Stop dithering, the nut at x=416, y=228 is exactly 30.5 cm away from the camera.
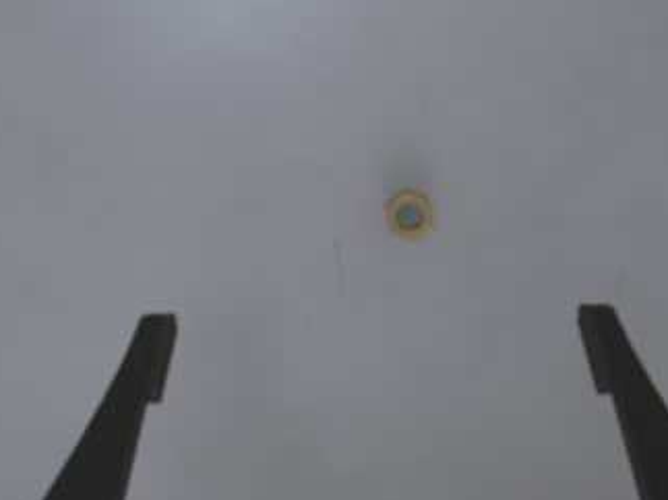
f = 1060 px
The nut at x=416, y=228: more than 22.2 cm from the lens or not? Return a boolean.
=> true
